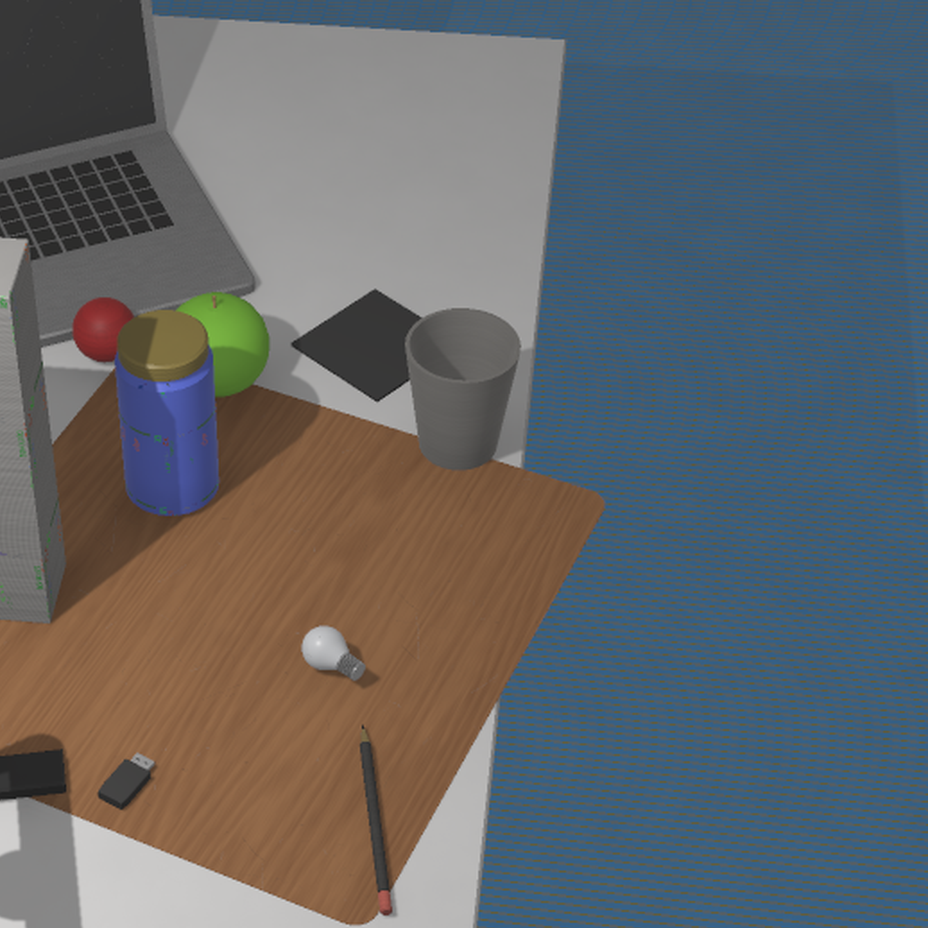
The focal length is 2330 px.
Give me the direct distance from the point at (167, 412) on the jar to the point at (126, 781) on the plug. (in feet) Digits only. 0.9
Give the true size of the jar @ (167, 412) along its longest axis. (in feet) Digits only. 0.5
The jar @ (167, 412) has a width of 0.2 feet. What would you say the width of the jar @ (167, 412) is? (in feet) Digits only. 0.2
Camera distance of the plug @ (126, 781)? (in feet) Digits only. 4.6
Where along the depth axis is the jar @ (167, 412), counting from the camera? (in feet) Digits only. 5
